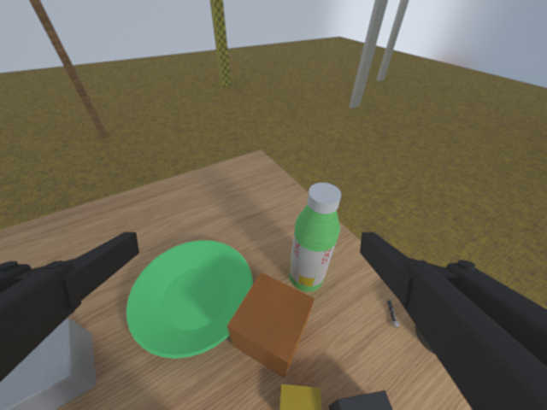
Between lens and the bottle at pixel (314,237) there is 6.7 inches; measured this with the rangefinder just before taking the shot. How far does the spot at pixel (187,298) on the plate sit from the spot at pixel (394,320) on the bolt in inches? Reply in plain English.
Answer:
Straight-line distance, the spot at pixel (394,320) on the bolt to the spot at pixel (187,298) on the plate: 7.1 inches.
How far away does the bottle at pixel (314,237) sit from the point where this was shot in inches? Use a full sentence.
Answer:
The distance between the lens and the bottle at pixel (314,237) is 6.7 inches.
